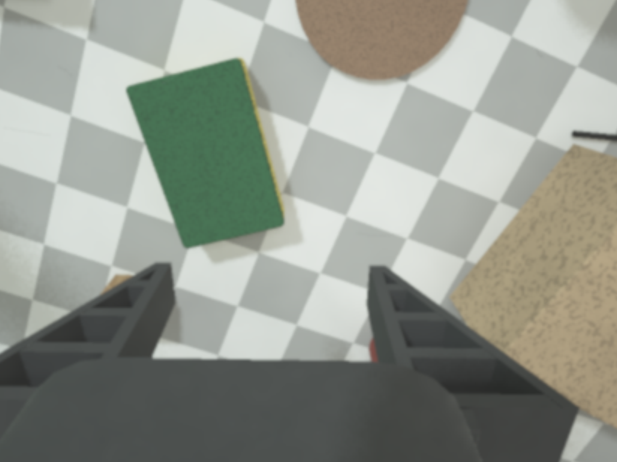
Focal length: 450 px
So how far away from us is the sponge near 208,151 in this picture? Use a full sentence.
The distance between the lens and the sponge near 208,151 is 9.5 inches.
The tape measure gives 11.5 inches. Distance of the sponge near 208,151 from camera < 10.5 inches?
no
